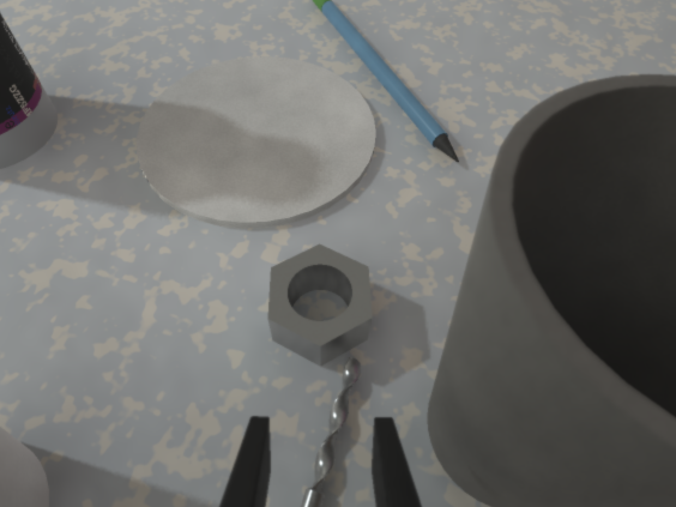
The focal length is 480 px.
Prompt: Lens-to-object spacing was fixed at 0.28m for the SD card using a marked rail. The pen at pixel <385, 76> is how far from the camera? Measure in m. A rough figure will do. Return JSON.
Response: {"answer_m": 0.23}

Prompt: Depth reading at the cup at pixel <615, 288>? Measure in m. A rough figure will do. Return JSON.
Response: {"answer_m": 0.12}

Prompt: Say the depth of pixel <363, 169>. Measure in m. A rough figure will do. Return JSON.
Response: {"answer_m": 0.2}

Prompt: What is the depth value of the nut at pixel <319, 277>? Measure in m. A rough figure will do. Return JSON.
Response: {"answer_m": 0.16}

